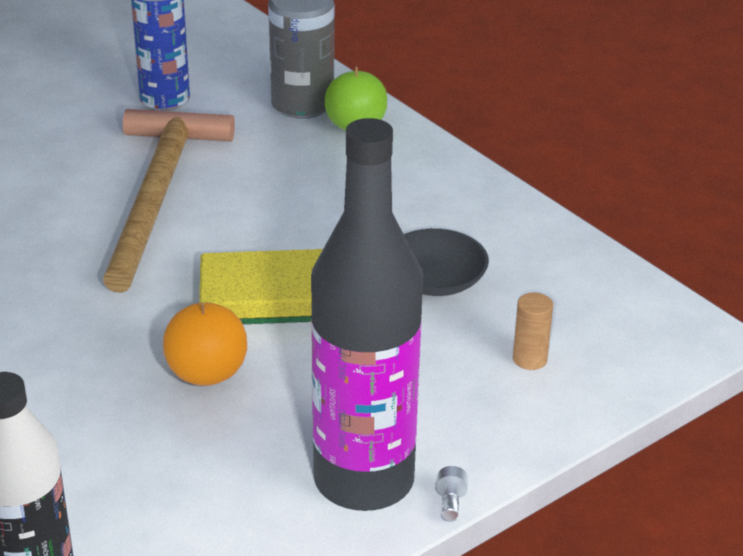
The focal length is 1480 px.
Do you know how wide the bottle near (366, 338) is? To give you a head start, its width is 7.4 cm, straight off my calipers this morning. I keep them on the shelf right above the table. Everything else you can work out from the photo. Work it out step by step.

Physical span: about 7.4 cm (from the question)
Answer: 7.4 cm
